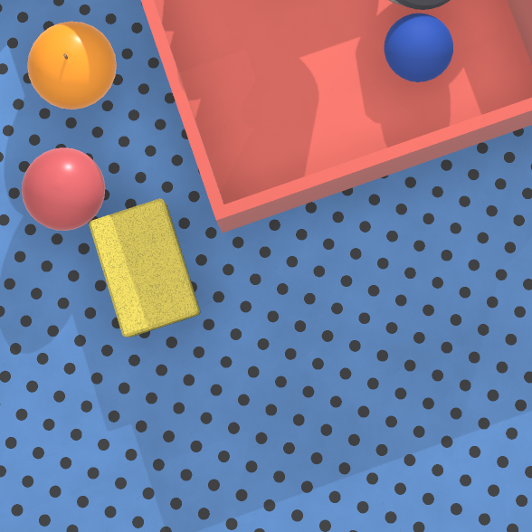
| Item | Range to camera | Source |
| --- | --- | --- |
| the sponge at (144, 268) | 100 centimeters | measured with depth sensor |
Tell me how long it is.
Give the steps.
Distance = 100.0 cm (your figure)
Opposite edges: (126, 210), (162, 325)
Apparent size = √((162 − 126)² + (325 − 210)²) = 121 px
Focal length ≈ 1530 px
Actual size = distance × apparent size / focal length = 100.0 × 121 / 1530 = 7.9 cm
